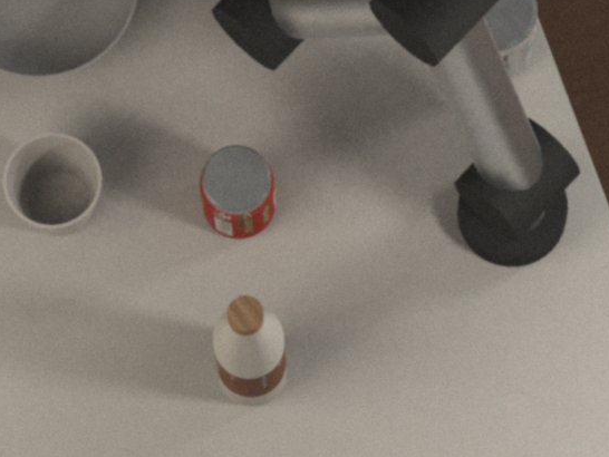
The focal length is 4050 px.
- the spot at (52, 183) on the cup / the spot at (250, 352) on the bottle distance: 0.3 meters
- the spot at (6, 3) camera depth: 3.6 meters
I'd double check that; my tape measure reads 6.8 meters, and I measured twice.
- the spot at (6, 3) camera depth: 6.8 meters
